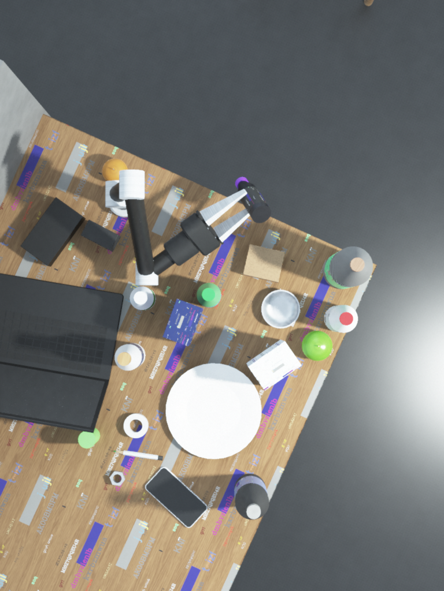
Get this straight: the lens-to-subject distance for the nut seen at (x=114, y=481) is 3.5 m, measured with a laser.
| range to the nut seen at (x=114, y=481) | 3.5 m |
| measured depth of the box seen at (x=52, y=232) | 3.5 m |
